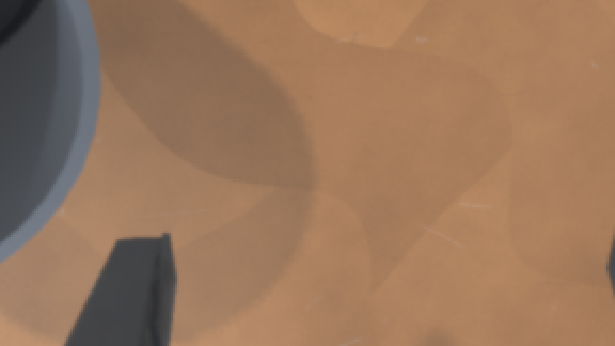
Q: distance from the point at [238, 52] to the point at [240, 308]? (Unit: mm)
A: Approx. 79 mm.
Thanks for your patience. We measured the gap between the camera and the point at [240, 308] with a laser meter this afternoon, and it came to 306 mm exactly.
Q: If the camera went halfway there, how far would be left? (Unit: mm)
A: 153 mm.
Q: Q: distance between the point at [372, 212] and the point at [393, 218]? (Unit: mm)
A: Approx. 7 mm.
